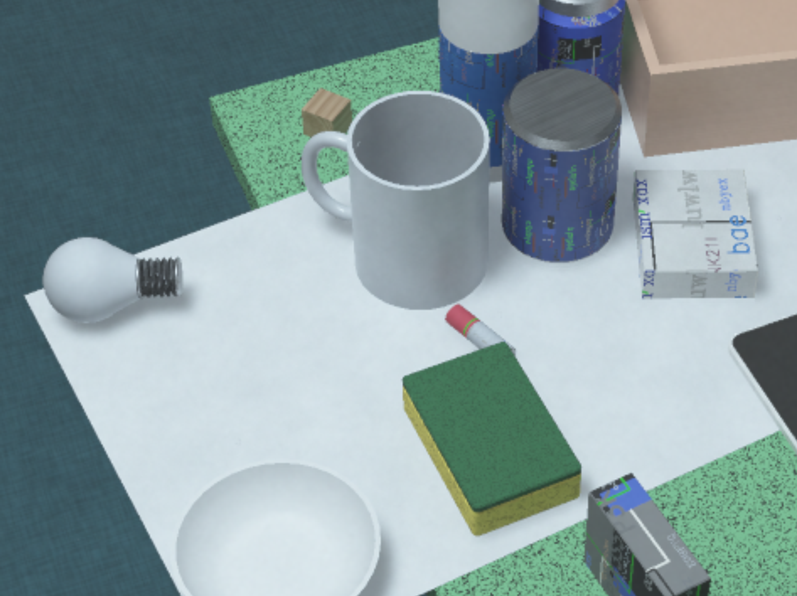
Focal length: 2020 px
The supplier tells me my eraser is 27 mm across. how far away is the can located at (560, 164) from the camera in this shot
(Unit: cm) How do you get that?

Real span: about 7.2 cm
Opposite edges: (502, 165), (617, 165)
Span in pixels = 617 - 502 = 115 px
Distance = focal length * real span / span in pixels = 2020 * 7.2 / 115 = 126.5 cm
